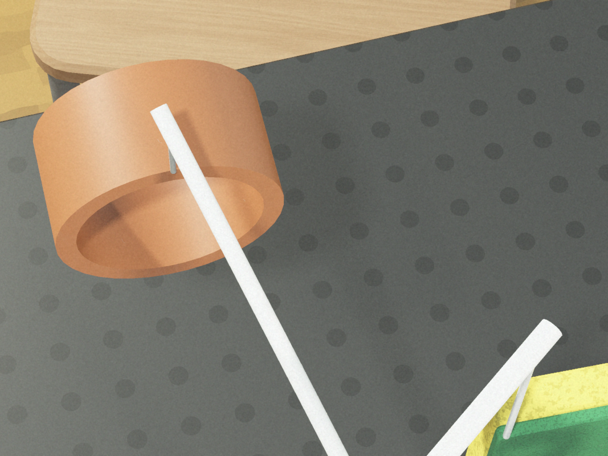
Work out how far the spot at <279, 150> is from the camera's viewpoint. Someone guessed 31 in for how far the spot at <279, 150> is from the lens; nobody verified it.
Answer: 44.8 in
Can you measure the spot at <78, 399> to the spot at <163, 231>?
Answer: 11.9 in
